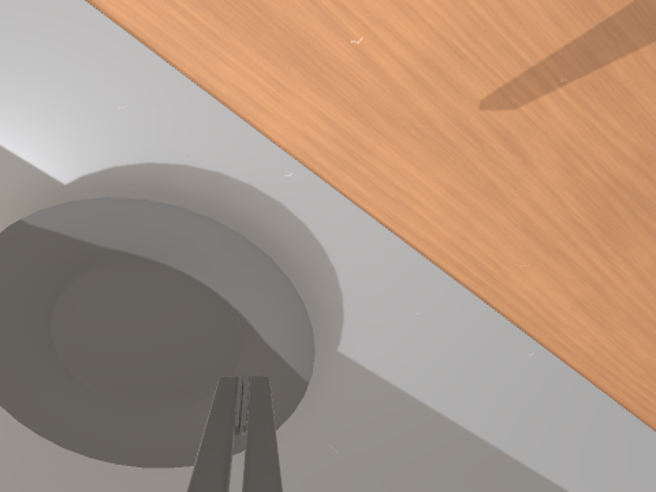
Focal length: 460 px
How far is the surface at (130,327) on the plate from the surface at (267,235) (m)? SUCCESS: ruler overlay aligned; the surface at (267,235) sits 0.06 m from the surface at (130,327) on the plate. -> 0.06m
